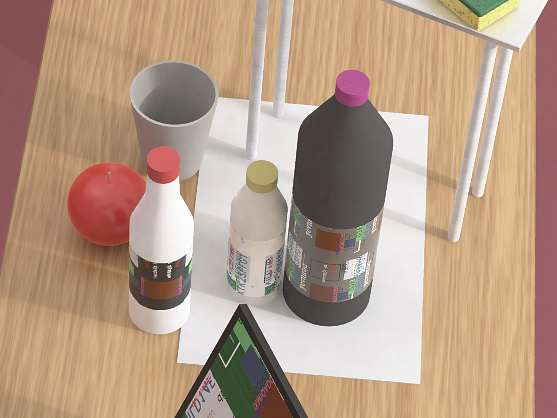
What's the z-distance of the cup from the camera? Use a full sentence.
Along the camera's viewing axis, the cup is 2.28 metres out.
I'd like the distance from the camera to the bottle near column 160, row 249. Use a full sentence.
Seen from the camera, the bottle near column 160, row 249 lies at a depth of 2.05 metres.
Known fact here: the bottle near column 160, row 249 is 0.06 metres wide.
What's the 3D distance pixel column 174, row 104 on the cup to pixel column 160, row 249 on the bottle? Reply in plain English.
Straight-line distance, pixel column 174, row 104 on the cup to pixel column 160, row 249 on the bottle: 0.28 metres.
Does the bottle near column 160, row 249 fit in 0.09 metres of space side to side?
Yes
